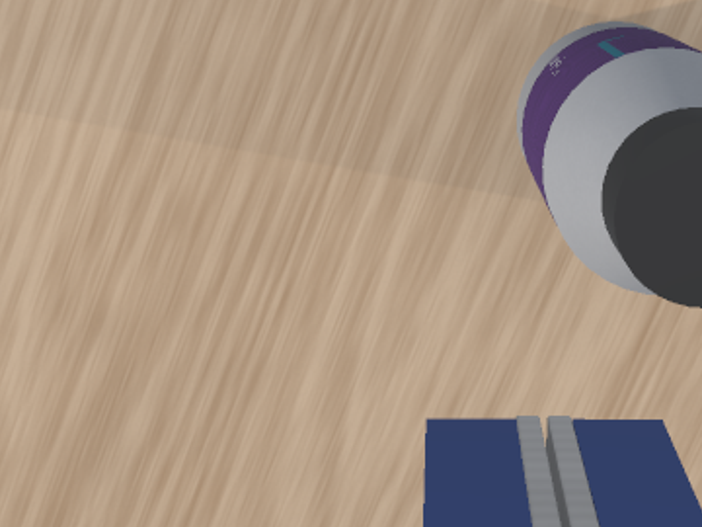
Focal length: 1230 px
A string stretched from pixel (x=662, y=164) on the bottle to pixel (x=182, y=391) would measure 151 millimeters.
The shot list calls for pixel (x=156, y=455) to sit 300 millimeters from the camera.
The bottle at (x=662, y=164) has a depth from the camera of 186 millimeters.
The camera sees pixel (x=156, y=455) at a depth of 305 millimeters.
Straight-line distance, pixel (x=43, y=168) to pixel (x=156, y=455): 74 millimeters.
